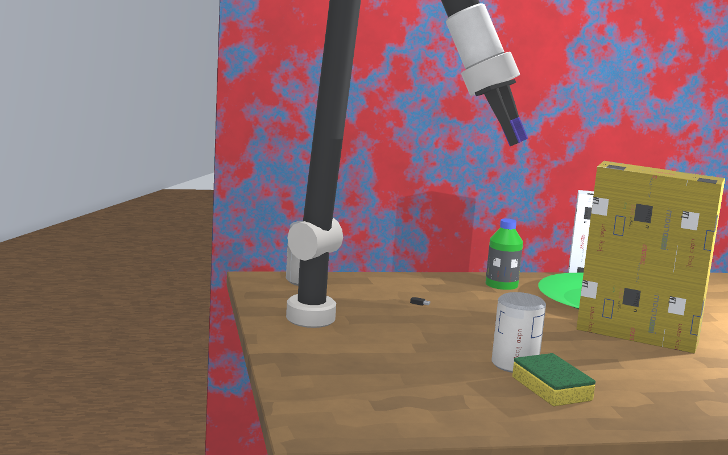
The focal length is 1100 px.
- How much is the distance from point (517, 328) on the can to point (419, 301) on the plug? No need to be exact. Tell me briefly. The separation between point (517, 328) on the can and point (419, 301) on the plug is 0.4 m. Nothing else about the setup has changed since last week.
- 0.4 m
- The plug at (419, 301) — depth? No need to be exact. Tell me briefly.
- 2.4 m from the camera.
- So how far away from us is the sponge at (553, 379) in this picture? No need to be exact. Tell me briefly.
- 2 m from the camera.
